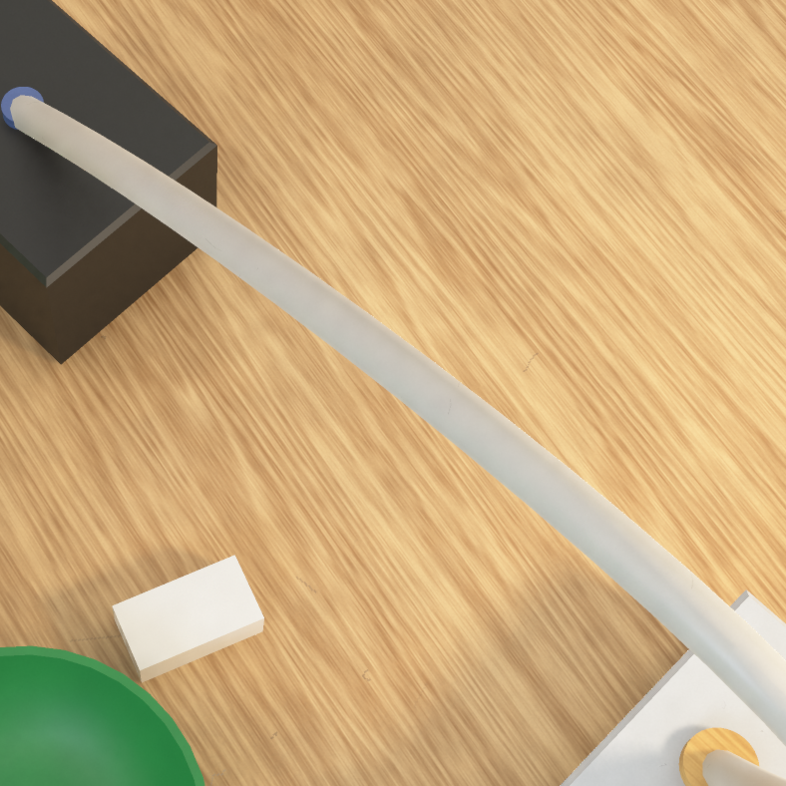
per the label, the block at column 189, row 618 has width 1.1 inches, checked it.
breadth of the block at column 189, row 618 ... 1.1 inches
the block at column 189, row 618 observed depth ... 23.2 inches
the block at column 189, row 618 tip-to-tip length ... 1.9 inches
